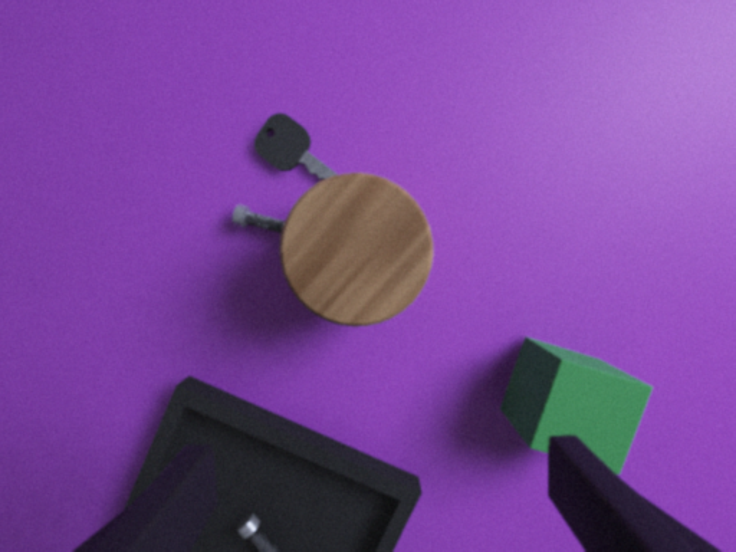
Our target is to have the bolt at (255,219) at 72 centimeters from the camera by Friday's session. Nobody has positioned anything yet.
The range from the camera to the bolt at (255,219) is 17.1 centimeters.
